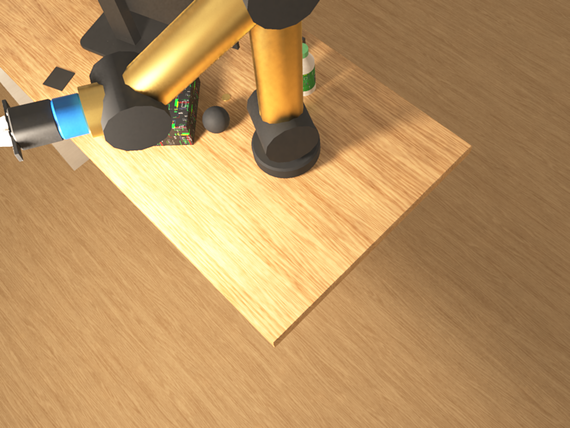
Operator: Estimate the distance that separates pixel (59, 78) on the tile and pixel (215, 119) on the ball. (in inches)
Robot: 16.6 in
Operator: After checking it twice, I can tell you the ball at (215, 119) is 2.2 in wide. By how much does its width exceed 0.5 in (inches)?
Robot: 1.7 in
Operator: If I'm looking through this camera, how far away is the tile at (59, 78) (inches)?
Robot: 51.5 in
